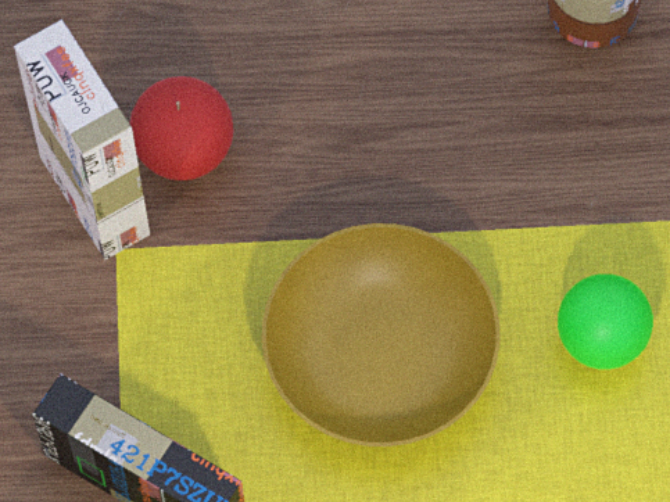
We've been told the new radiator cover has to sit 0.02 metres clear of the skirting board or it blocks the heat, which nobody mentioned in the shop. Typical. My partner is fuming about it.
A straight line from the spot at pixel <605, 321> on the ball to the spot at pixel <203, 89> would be 0.3 metres long.
